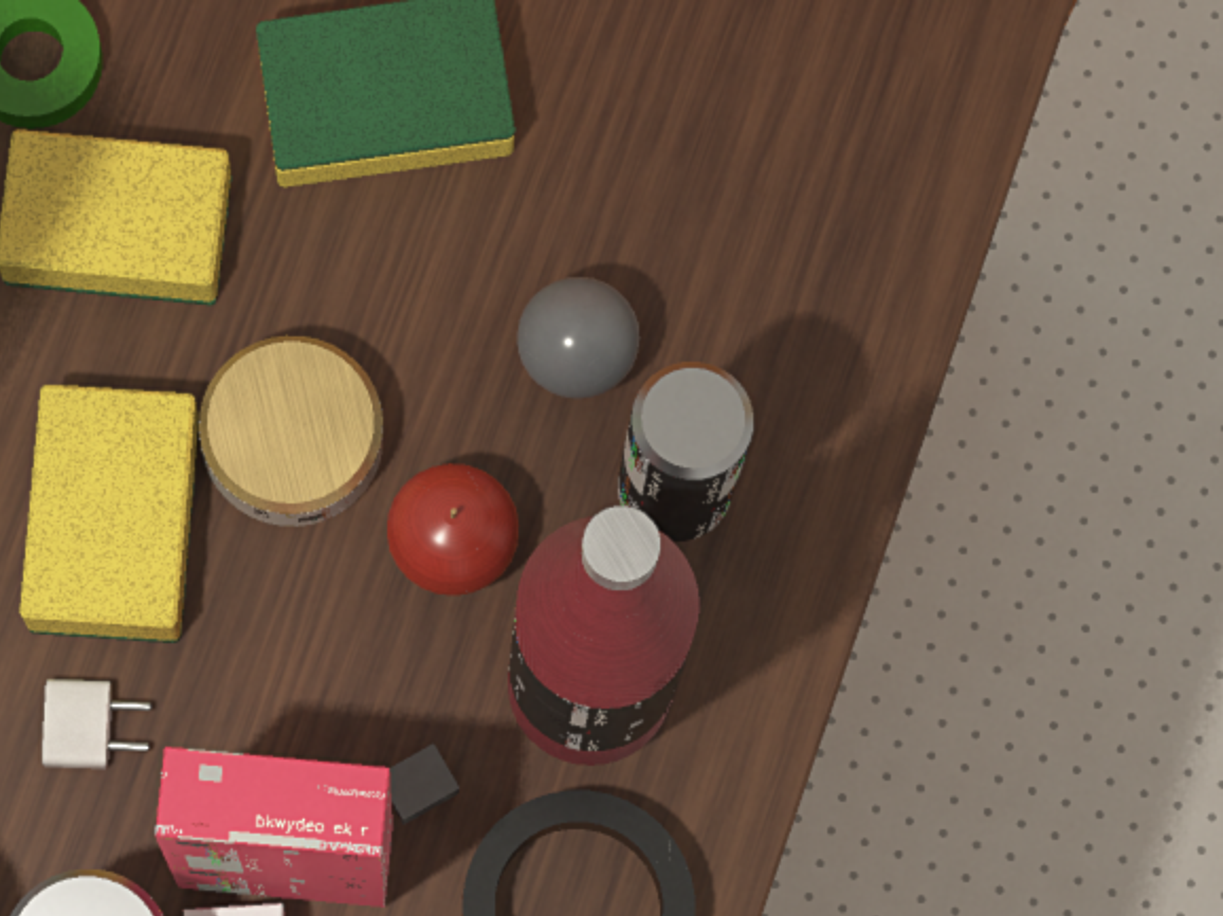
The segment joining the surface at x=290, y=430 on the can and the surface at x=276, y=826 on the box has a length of 0.24 m.
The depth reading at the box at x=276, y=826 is 1.65 m.
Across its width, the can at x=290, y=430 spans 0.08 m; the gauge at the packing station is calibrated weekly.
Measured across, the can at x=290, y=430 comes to 0.08 m.
